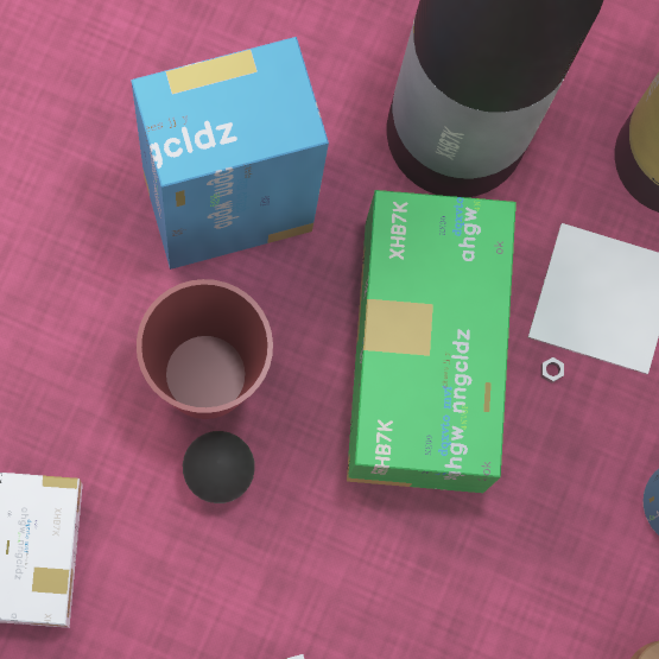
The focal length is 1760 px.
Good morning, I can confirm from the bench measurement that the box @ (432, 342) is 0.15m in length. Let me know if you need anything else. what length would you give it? 0.15m
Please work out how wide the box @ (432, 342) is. 0.075m
